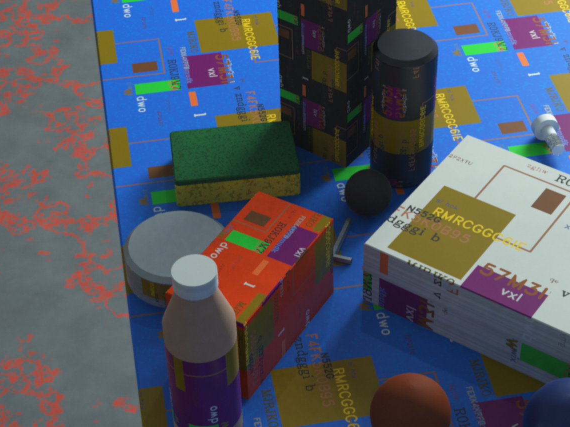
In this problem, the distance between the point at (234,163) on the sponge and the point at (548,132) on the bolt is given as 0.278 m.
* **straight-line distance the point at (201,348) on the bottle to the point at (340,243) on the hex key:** 0.251 m
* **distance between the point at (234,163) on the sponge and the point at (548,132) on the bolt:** 0.278 m
